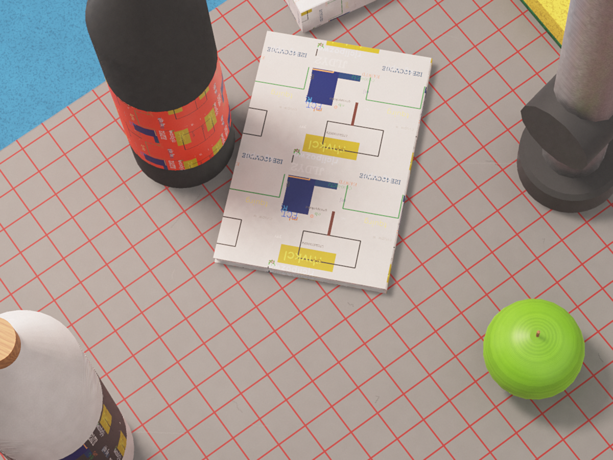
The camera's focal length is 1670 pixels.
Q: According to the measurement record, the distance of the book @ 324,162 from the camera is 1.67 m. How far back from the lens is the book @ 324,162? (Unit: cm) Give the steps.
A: Distance = 167.0 cm (given)
There's nothing to calculate: the depth is 167.0 cm.
